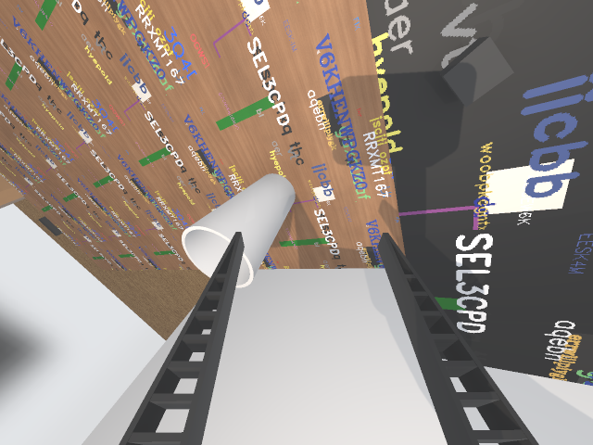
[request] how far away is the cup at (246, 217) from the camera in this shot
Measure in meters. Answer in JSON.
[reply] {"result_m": 0.175}
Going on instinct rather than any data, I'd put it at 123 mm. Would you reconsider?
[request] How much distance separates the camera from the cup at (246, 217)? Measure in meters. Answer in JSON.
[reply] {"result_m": 0.175}
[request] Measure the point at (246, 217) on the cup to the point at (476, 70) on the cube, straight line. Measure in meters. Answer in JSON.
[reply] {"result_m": 0.169}
